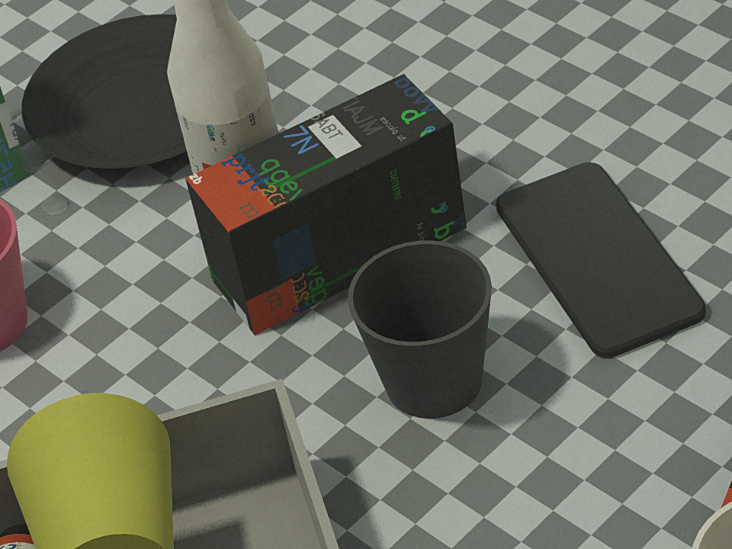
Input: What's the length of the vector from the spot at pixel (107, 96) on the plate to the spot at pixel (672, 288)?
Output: 0.45 meters
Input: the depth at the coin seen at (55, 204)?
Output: 1.41 meters
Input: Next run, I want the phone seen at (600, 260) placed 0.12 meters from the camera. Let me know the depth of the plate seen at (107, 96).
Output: 1.48 meters
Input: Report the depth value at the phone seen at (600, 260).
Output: 1.3 meters
